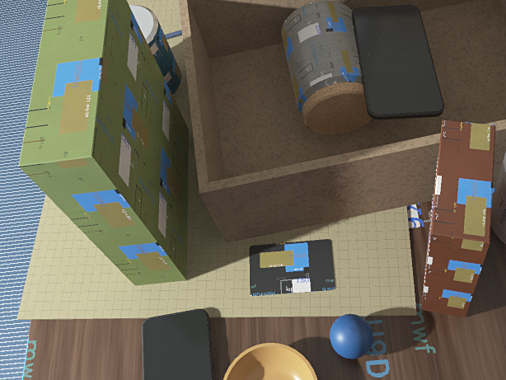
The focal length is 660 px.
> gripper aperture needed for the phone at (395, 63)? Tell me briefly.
The width of the phone at (395, 63) is 77 mm.
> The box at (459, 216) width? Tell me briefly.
The width across the box at (459, 216) works out to 42 mm.
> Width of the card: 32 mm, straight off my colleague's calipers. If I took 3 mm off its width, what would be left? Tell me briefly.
That would be 29 mm.
